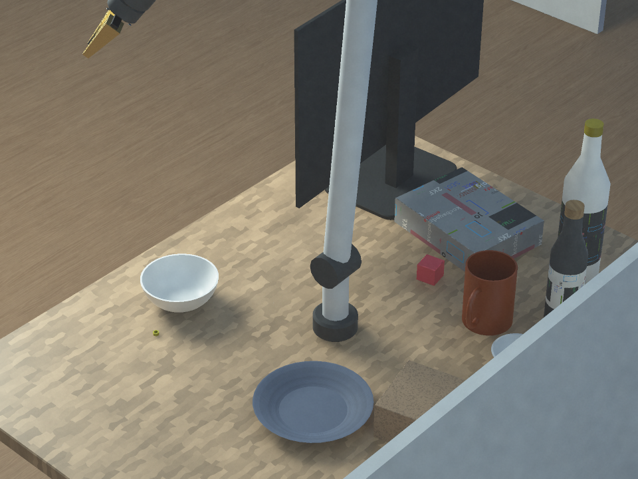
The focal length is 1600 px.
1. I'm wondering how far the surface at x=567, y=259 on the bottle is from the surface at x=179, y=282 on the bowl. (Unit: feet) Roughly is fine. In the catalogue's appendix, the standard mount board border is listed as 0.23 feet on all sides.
2 feet
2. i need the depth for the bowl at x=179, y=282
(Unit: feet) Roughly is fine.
9 feet
